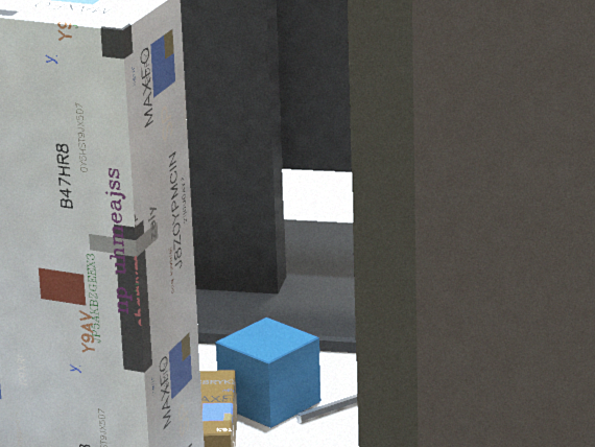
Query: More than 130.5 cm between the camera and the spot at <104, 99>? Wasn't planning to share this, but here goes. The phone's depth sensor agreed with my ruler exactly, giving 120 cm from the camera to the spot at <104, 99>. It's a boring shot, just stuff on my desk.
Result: no
